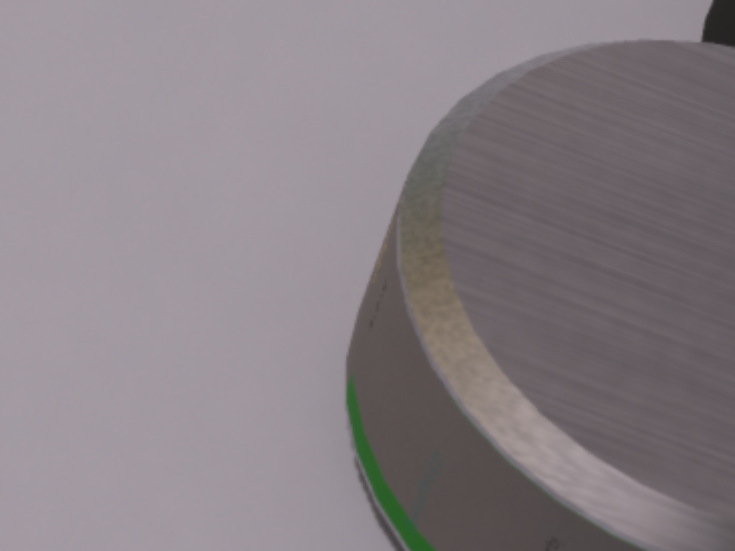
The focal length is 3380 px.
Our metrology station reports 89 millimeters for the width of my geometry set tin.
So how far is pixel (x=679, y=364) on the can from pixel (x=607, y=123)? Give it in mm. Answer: Just about 38 millimeters.
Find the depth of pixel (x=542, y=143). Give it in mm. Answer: Roughly 401 millimeters from the viewpoint.
